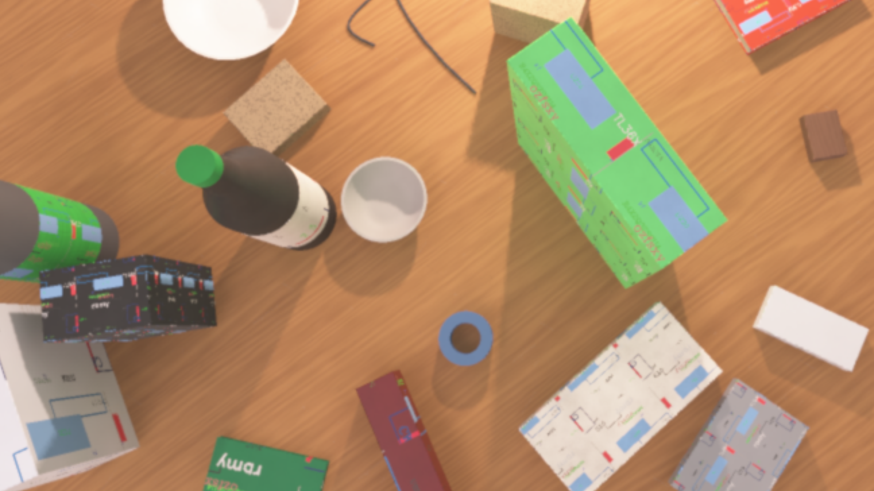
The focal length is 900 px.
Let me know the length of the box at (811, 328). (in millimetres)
approximately 107 mm
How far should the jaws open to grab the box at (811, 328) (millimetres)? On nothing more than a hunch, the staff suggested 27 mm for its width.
approximately 47 mm
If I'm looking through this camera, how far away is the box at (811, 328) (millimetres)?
approximately 927 mm
